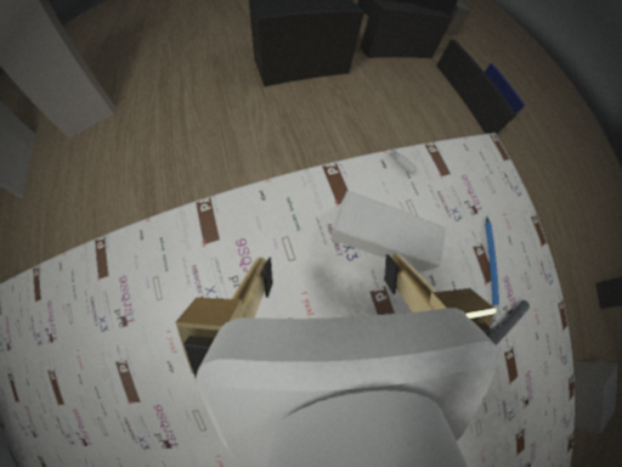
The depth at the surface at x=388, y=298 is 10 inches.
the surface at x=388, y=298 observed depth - 10 inches
